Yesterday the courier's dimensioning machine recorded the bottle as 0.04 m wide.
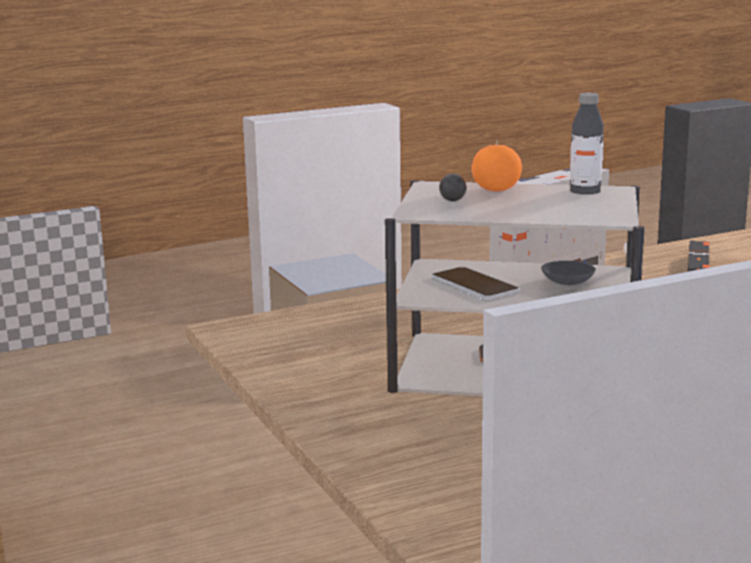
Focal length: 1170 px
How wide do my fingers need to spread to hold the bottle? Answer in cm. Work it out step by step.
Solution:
Physical span = 4.0 cm (from the question)
So the width is 4.0 cm.
